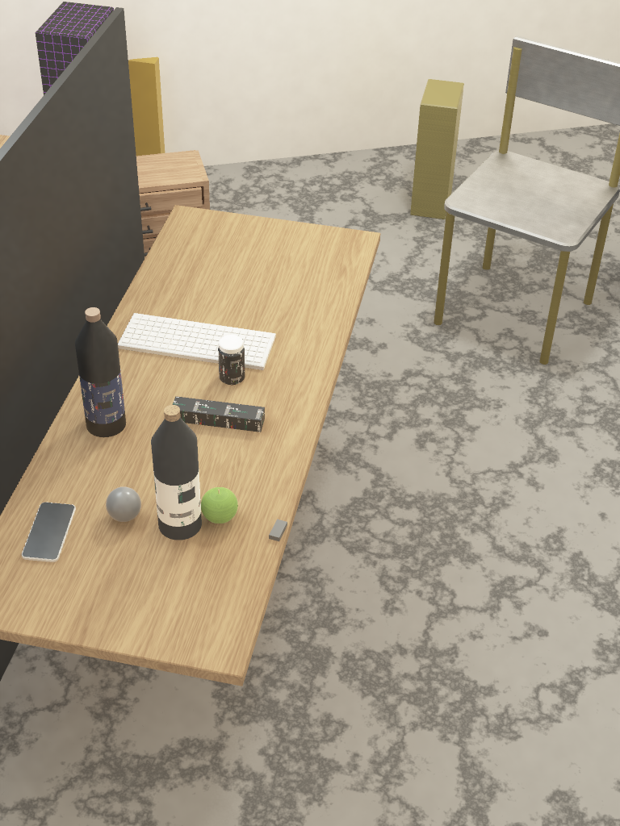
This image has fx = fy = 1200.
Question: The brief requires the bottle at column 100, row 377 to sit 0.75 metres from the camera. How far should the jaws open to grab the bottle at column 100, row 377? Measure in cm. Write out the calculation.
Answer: Distance ≈ 254.5 cm
Edges: (79, 374), (120, 370)
Size in the image = √((120 − 79)² + (374 − 370)²) = 41 px
Physical size = distance × size in the image ÷ focal length = 254.5 × 41 ÷ 1200 = 8.7 cm
